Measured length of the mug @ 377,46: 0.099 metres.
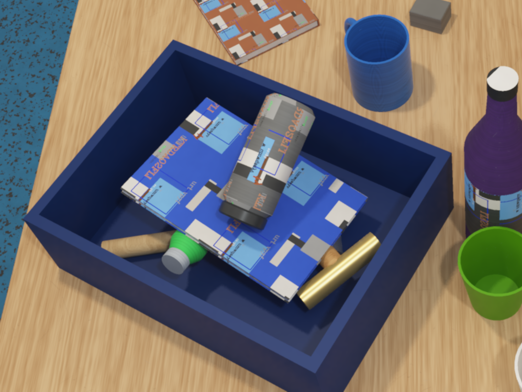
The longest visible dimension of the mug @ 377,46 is 0.099 metres.
